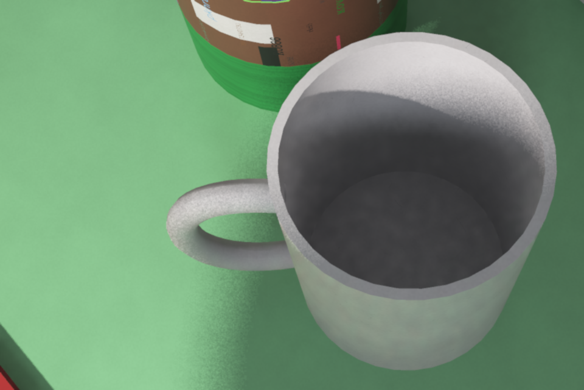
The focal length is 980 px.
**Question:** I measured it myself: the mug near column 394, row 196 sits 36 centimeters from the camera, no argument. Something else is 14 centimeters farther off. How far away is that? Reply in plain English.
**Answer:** Going by the figure you gave, it's 50 centimeters.

